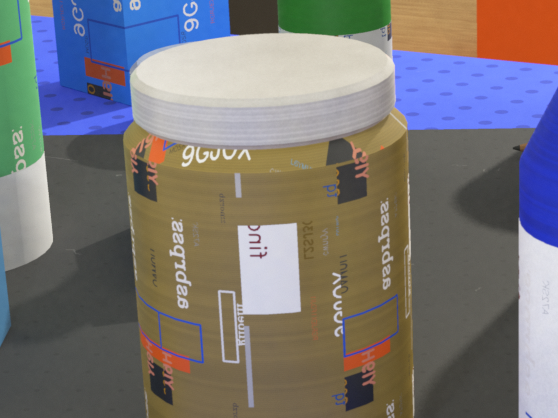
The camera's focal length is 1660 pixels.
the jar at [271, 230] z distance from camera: 467 mm.
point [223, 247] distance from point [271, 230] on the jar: 15 mm.
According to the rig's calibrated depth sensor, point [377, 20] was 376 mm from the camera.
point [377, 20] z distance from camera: 376 mm.
